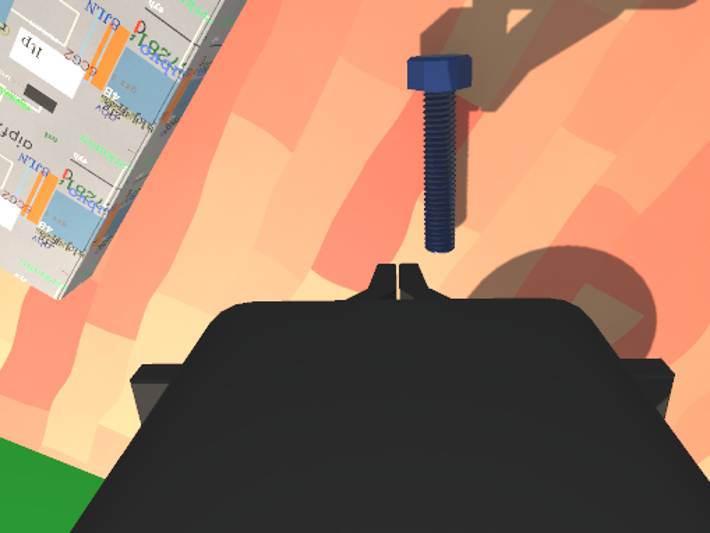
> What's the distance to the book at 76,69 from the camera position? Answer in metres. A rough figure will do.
0.16 m
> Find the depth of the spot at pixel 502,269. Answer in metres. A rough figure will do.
0.2 m
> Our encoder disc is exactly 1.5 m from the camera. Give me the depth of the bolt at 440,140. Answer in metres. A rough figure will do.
0.17 m
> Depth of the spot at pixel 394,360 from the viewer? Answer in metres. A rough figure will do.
0.07 m
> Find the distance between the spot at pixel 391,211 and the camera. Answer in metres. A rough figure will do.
0.2 m
